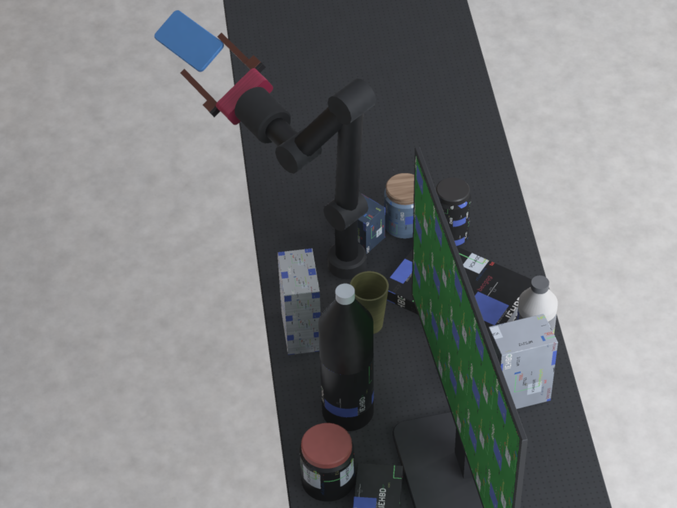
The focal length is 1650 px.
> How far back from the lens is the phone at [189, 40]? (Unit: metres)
2.97
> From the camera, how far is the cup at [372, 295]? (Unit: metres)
2.9
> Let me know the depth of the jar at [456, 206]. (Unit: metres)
2.96
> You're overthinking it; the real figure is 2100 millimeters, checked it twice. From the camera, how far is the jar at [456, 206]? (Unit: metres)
2.1
